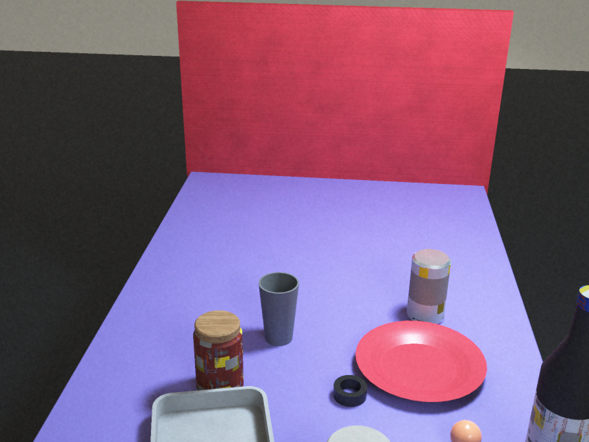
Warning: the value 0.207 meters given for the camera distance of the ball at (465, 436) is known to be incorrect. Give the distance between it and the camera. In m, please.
~0.965 meters
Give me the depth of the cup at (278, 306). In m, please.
~1.153 meters
